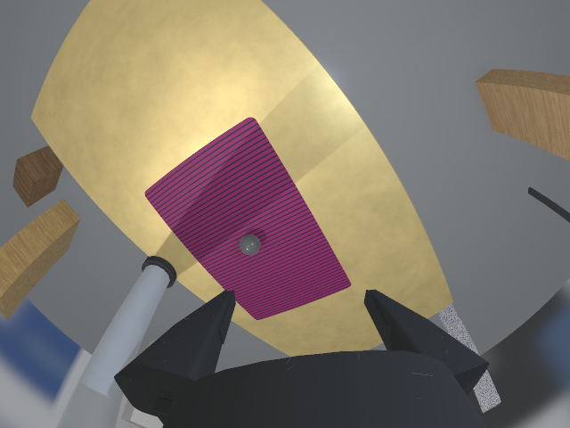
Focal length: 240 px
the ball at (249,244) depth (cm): 43.4
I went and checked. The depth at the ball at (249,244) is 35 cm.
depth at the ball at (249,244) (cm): 35
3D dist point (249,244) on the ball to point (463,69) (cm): 116.2
